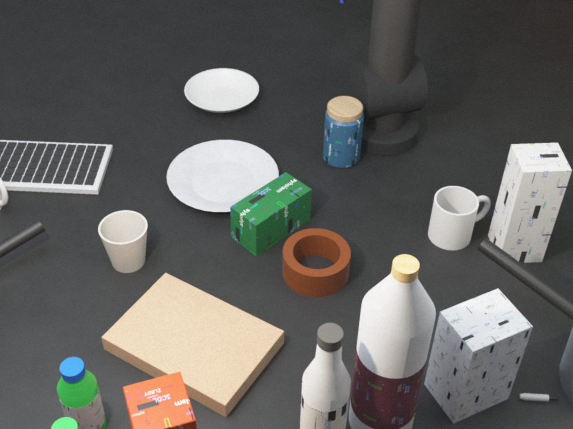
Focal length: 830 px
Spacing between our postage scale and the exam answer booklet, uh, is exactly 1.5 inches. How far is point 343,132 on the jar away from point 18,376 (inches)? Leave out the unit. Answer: 26.9
